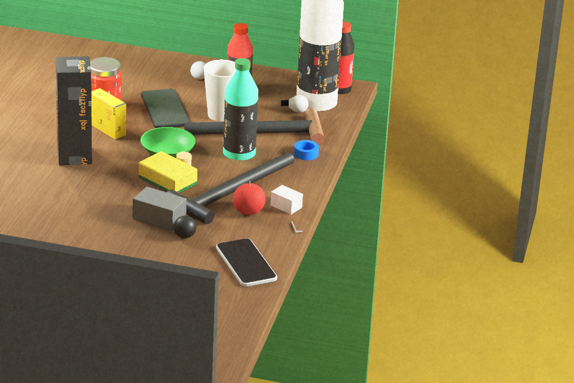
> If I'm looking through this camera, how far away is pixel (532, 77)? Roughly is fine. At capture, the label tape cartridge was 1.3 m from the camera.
6.3 m or so.
